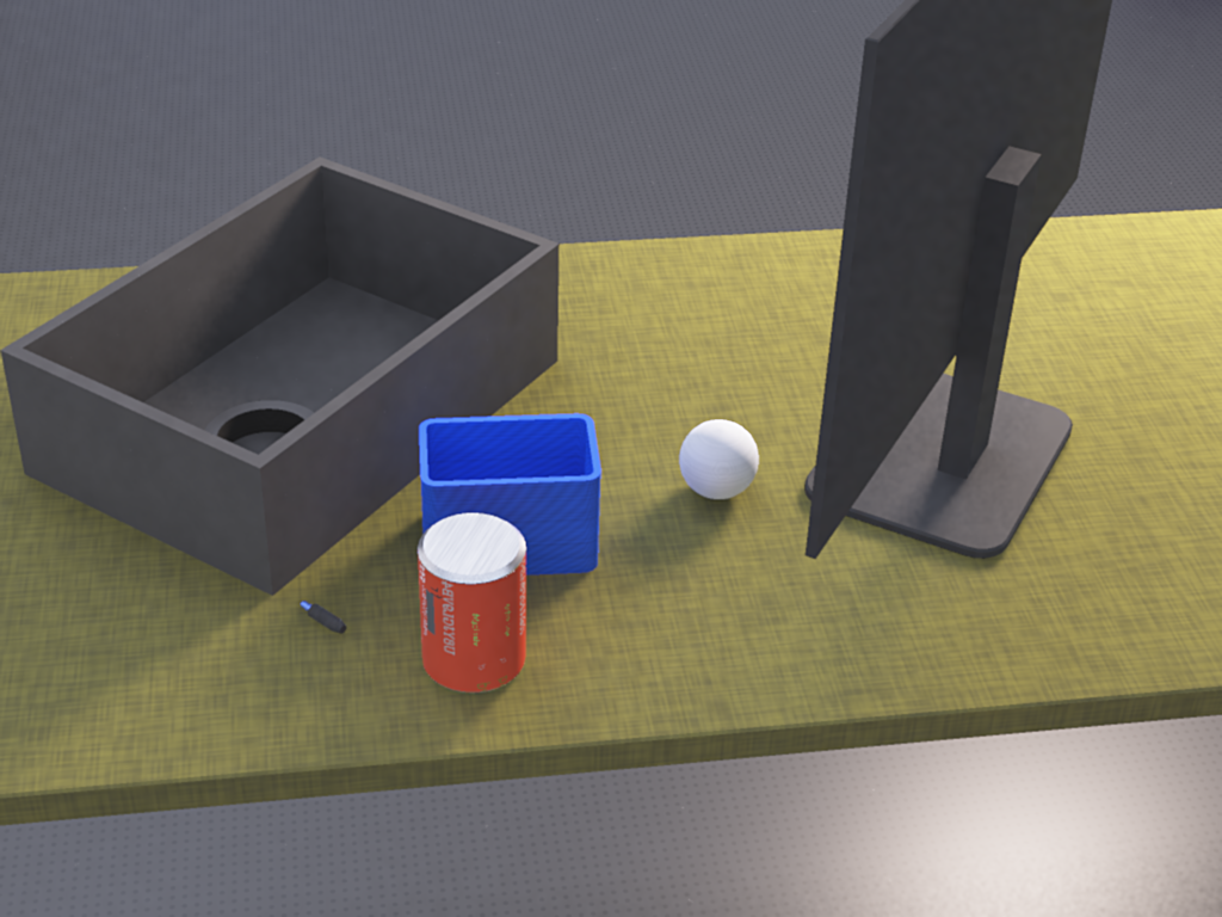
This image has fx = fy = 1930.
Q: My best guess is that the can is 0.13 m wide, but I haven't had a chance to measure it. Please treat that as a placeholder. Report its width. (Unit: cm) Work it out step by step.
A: Depth ≈ 133.4 cm
Opposite edges: (420, 602), (524, 602)
Apparent span = 524 - 420 = 104 px
Physical span = depth * apparent span / focal length = 133.4 * 104 / 1930 = 7.2 cm
